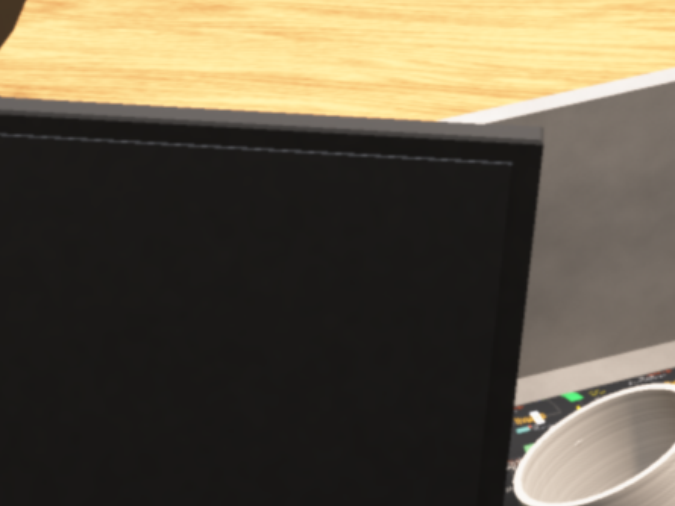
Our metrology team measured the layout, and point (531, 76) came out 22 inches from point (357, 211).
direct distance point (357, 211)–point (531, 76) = 22 inches
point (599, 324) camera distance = 47.4 inches
